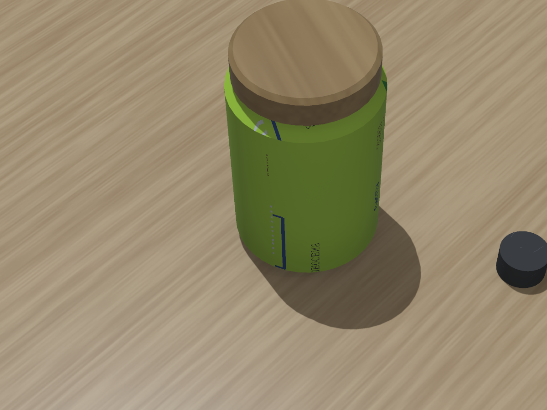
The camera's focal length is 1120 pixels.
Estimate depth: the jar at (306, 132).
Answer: 17 inches
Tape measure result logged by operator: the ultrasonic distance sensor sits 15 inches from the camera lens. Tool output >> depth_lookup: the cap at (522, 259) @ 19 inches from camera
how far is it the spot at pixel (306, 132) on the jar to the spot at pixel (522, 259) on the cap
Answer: 5 inches
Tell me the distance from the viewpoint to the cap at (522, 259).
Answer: 19 inches
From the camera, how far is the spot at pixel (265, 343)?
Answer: 19 inches
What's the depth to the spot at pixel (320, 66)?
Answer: 17 inches
